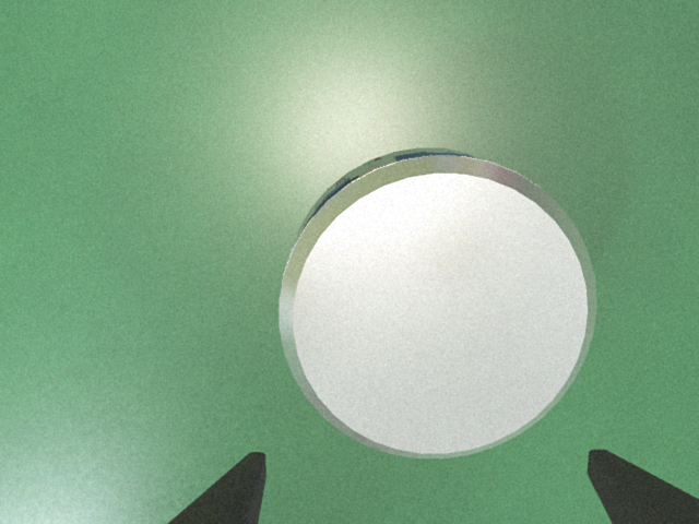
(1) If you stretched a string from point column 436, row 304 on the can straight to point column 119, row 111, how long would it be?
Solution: roughly 10.6 cm
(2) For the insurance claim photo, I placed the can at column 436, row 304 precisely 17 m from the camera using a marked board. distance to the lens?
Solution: About 17.1 cm, going by the photo. Is 17 m a typo?
